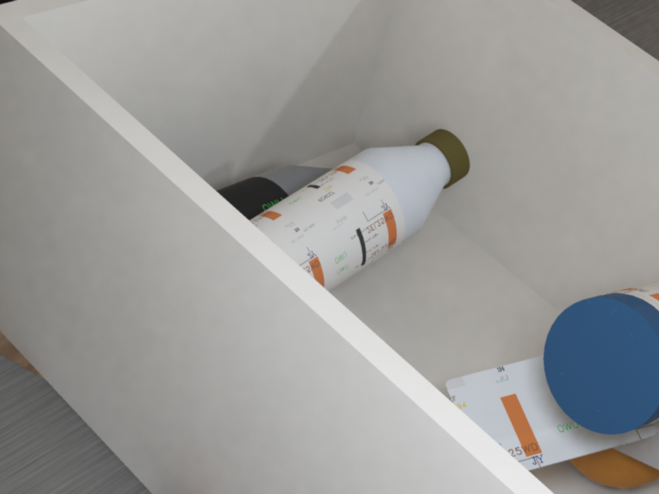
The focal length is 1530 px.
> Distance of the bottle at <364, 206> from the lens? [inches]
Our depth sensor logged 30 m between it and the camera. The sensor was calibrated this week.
About 30.3 in, going by the photo. Is 30 m a typo?
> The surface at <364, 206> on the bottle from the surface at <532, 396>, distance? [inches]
Somewhere around 5.2 in.
